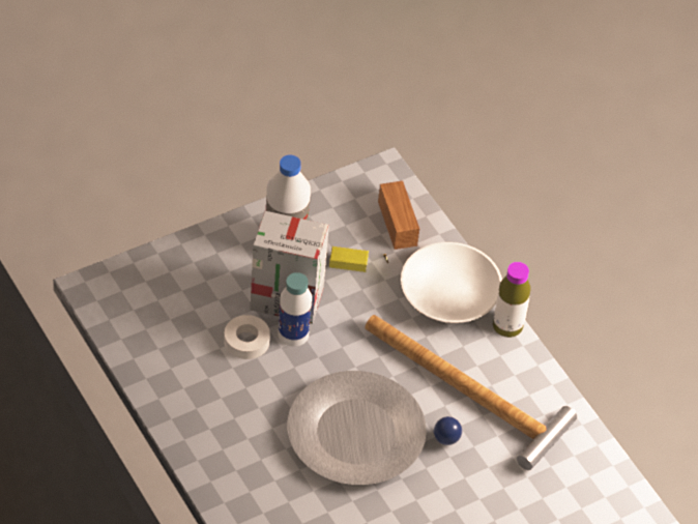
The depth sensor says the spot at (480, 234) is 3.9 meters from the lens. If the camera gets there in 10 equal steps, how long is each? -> 0.39 meters.
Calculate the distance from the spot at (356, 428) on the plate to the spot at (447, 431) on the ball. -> 0.11 meters.
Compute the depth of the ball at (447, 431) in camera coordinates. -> 2.76 meters.
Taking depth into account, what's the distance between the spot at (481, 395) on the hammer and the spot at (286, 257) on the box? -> 0.28 meters.
